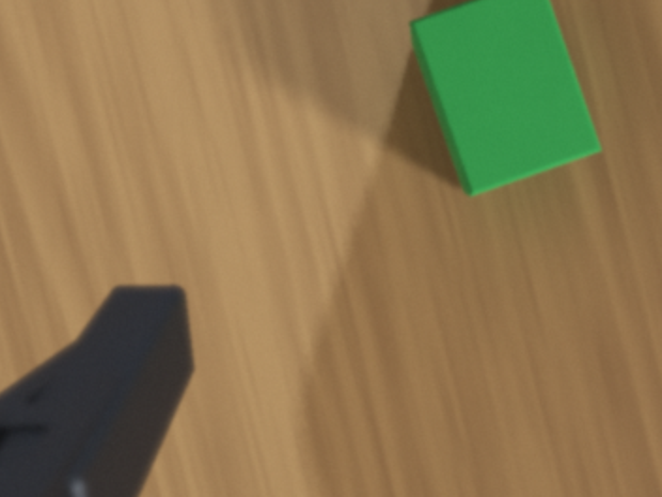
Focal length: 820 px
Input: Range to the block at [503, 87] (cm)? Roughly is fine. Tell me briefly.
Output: Roughly 16 centimetres from the viewpoint.
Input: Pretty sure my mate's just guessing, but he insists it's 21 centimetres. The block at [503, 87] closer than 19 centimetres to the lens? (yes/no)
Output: yes
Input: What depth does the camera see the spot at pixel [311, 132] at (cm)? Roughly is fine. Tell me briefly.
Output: About 20 centimetres from the camera.
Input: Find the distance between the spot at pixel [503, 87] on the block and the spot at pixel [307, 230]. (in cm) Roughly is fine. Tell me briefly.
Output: Just about 6 centimetres.
